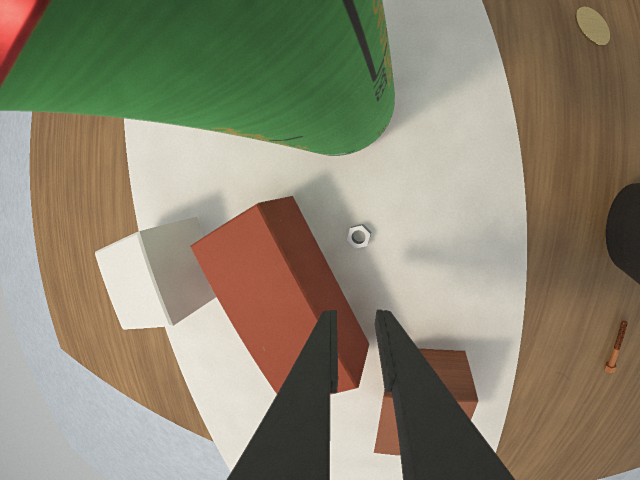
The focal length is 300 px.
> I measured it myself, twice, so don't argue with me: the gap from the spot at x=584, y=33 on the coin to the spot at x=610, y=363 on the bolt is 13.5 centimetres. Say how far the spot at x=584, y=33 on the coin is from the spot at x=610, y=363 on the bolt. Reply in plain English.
I get 13.5 centimetres.
